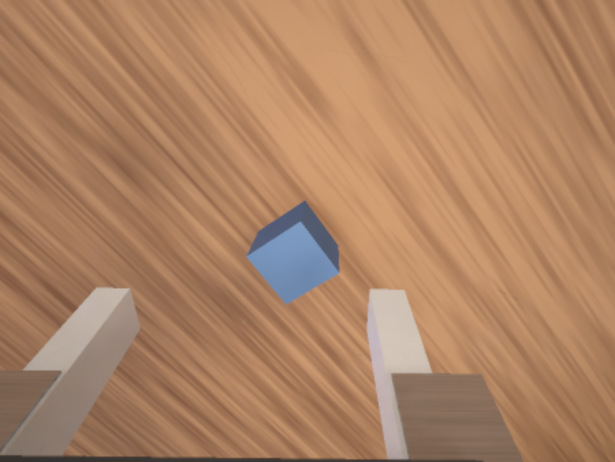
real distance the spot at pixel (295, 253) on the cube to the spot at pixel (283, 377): 10.9 centimetres
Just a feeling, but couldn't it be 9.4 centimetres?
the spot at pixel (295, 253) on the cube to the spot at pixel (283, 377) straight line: 10.9 centimetres
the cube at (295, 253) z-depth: 18.1 centimetres
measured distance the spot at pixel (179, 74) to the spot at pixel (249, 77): 3.4 centimetres
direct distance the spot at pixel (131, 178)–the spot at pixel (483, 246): 19.2 centimetres
